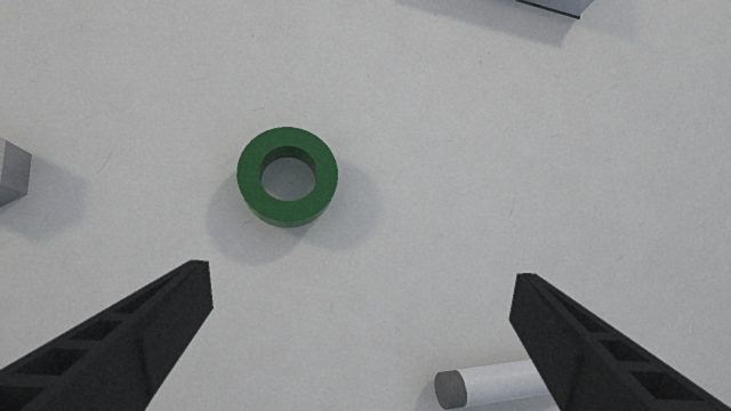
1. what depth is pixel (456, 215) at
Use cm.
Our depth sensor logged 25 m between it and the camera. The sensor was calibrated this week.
25 m can't be right. It looks like about 25cm.
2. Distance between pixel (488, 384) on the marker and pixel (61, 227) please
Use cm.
About 24cm.
